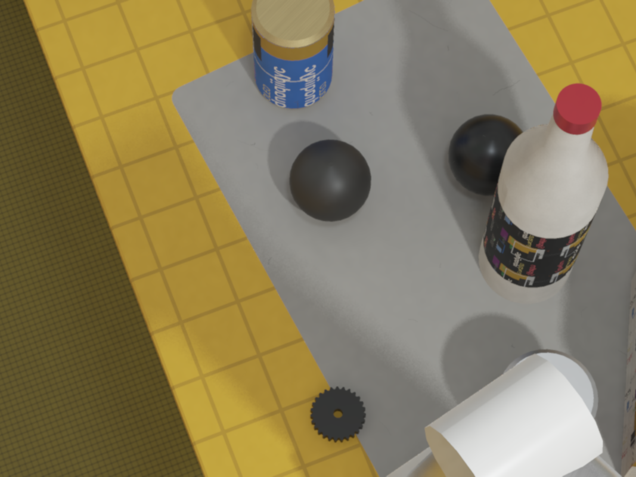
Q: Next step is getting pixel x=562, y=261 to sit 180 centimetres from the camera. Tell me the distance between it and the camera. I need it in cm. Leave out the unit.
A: 137
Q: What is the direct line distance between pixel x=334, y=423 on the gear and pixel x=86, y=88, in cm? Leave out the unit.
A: 36
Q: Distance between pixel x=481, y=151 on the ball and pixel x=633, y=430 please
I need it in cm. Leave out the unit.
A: 25
